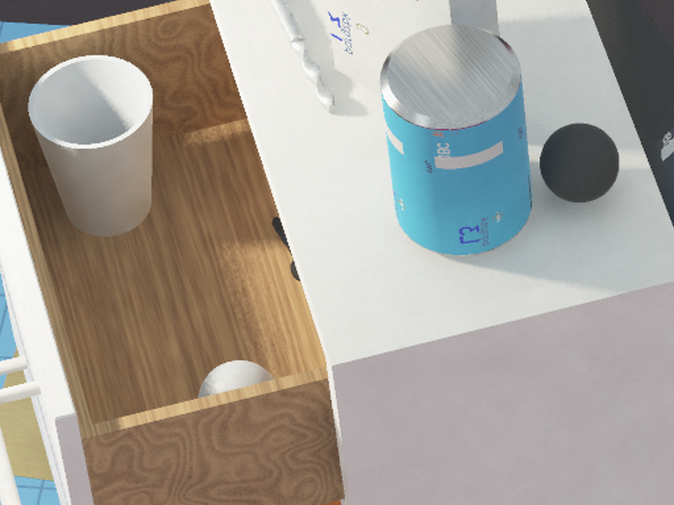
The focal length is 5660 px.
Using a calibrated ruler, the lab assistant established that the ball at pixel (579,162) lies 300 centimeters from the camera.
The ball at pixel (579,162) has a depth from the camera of 300 centimeters.
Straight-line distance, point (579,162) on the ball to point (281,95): 19 centimeters.
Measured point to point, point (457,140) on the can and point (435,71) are 4 centimeters apart.
